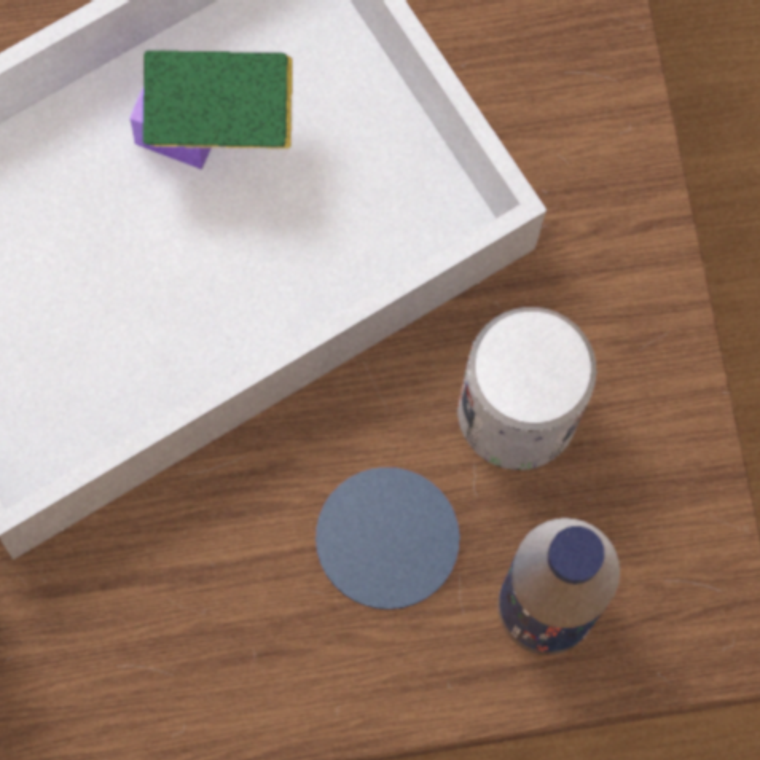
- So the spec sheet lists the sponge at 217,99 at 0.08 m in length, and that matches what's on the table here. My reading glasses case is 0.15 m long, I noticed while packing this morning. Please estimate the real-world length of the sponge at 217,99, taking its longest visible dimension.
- It's 0.08 m long.
